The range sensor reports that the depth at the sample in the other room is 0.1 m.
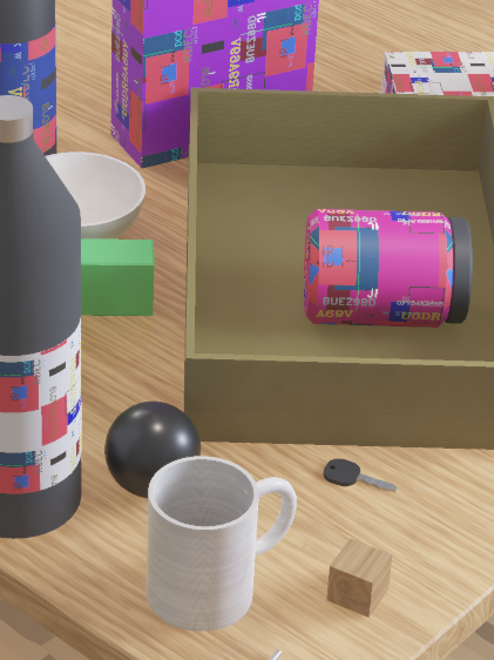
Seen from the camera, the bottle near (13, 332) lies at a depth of 1.27 m.
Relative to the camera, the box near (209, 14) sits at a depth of 1.69 m.
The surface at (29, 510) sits 1.36 m from the camera.
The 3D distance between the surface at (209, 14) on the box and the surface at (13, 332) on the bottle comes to 0.52 m.
